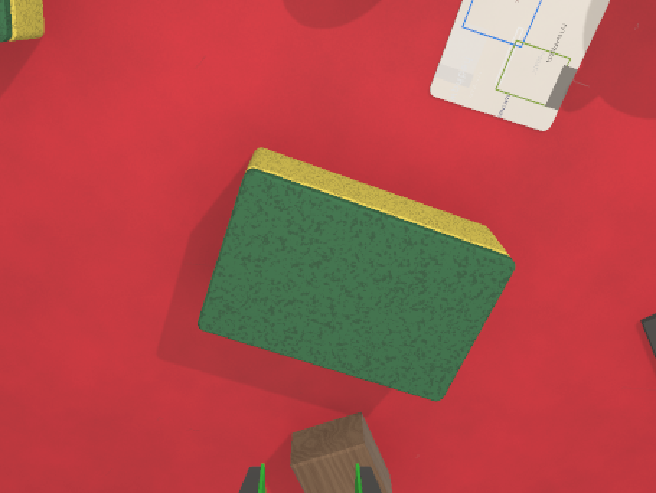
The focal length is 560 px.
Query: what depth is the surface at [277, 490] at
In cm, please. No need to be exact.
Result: The camera is 32 cm from the surface at [277, 490].
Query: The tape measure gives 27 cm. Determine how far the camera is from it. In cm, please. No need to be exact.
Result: 27 cm.
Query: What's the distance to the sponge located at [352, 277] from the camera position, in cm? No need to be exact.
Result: 19 cm from the camera.
